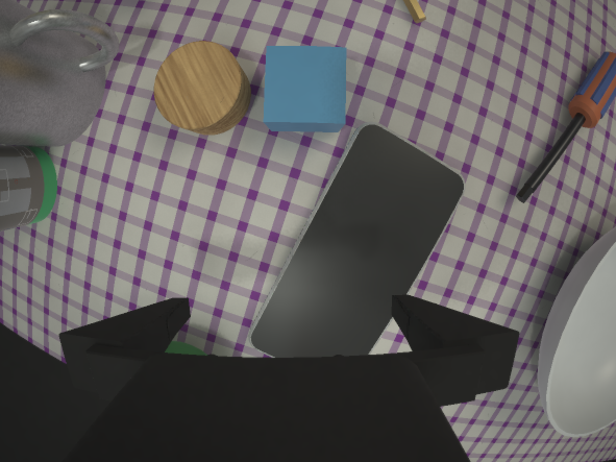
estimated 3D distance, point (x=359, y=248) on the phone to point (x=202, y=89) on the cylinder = 5 inches
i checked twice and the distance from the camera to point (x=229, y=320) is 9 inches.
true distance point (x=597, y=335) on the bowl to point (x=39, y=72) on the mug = 18 inches
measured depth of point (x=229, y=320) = 9 inches
